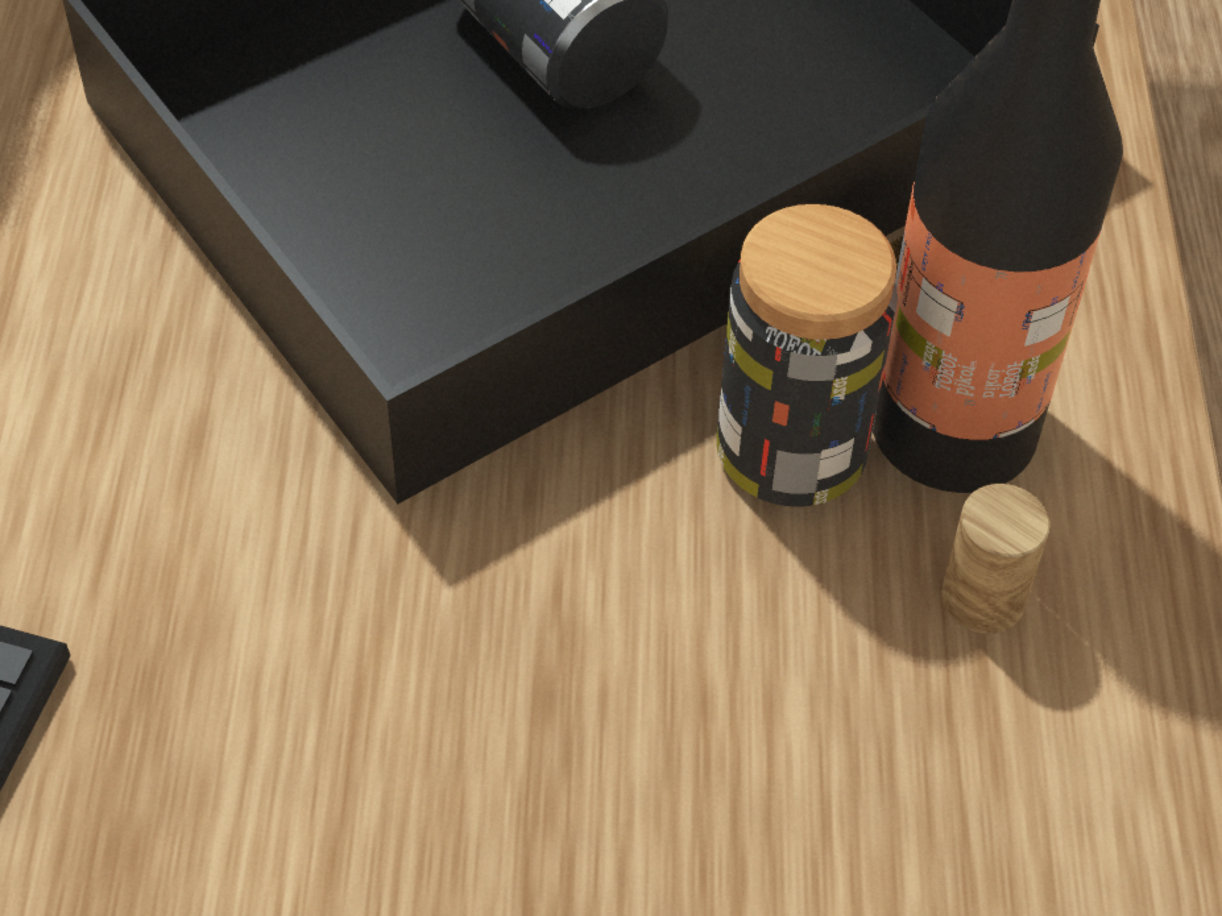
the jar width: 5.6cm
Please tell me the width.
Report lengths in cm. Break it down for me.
Actual size = 5.6 cm (given)
Answer: 5.6 cm
